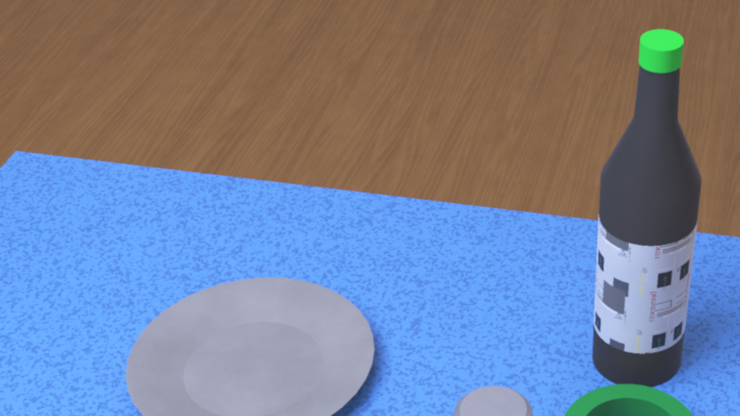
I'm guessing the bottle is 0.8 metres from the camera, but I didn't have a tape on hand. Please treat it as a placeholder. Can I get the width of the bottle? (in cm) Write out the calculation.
Depth ≈ 94.5 cm
Edges: (598, 204), (697, 210)
Span in the image = √((697 − 598)² + (210 − 204)²) = 99 px
Focal length ≈ 1260 px
Physical span = depth × span in the image ÷ focal length = 94.5 × 99 ÷ 1260 = 7.4 cm
